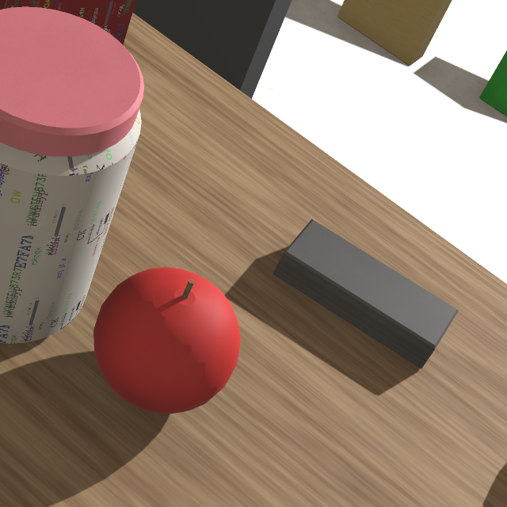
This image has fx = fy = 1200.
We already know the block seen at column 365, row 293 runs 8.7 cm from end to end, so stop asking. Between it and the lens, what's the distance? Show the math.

Physical size = 8.7 cm, as given
Edges: (289, 245), (440, 339)
Size in pixels = sqrt((440 - 289)**2 + (339 - 245)**2) = 178 px
Distance = focal length * physical size / size in pixels = 1200 * 8.7 / 178 = 58.7 cm
